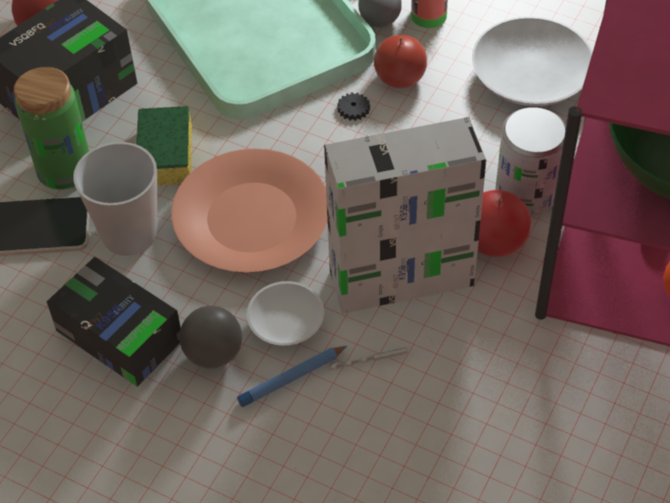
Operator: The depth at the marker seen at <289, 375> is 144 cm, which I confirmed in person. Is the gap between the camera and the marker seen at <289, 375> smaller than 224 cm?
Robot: yes
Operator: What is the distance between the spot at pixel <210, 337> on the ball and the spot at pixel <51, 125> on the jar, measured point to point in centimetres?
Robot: It comes to 32 cm.
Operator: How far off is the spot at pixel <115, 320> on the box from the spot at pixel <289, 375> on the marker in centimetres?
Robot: 19 cm
